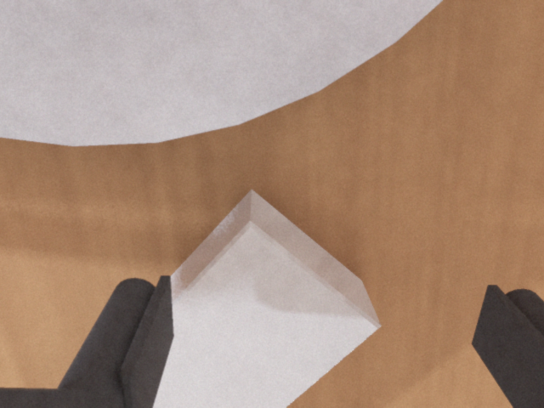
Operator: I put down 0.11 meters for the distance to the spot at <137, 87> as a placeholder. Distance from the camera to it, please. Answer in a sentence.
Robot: The distance between the lens and the spot at <137, 87> is 0.083 meters.
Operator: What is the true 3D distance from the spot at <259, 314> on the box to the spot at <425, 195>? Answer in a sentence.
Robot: Taking depth into account, the spot at <259, 314> on the box and the spot at <425, 195> are 0.054 meters apart.
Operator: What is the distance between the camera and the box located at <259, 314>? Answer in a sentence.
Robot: The depth of the box located at <259, 314> is 0.098 meters.
